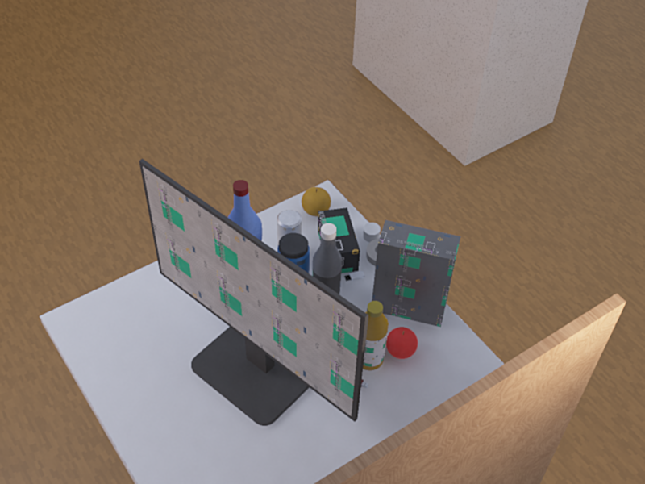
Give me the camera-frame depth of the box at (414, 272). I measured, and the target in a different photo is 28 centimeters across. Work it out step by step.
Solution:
True size ≈ 15.2 cm
Opposite edges: (375, 265), (450, 281)
Apparent size = √((450 - 375)² + (281 - 265)²) = 77 px
Focal length ≈ 870 px
Distance from the camera = focal length · true size / apparent size = 870 · 15.2 / 77 = 171.7 cm
